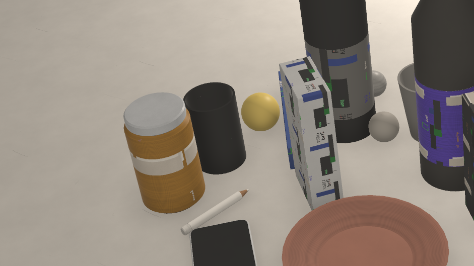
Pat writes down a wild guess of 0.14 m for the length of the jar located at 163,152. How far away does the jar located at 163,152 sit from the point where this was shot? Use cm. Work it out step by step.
Actual size ~ 15.9 cm
Edges: (149, 94), (179, 211)
Apparent size = sqrt((179 - 149)**2 + (211 - 94)**2) = 121 px
Focal length ~ 910 px
Distance from the camera = focal length * actual size / apparent size = 910 * 15.9 / 121 = 119.6 cm
